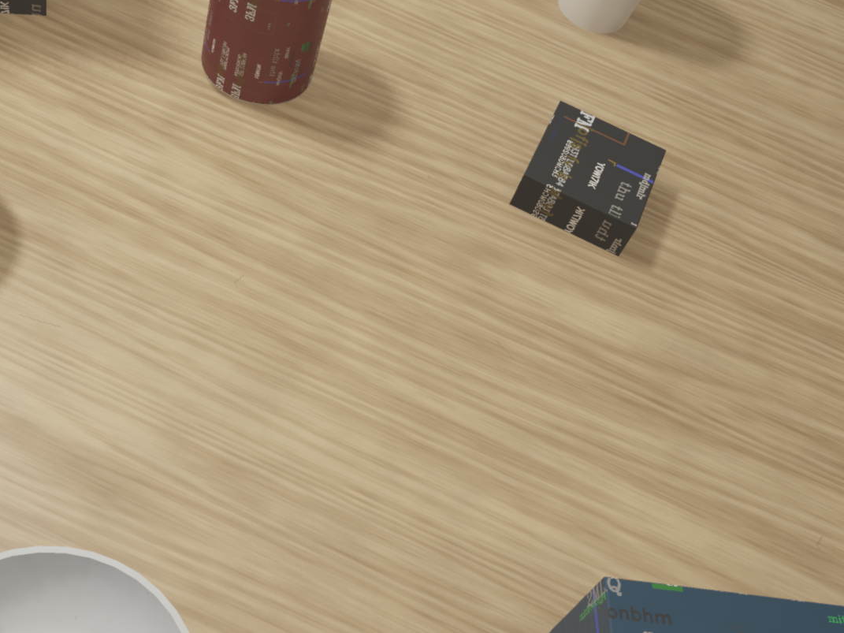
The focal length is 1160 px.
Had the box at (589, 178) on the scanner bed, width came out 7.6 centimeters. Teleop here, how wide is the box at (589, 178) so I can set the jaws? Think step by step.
Real size ~ 7.6 cm (from the question)
There's nothing to calculate: the width is 7.6 cm.
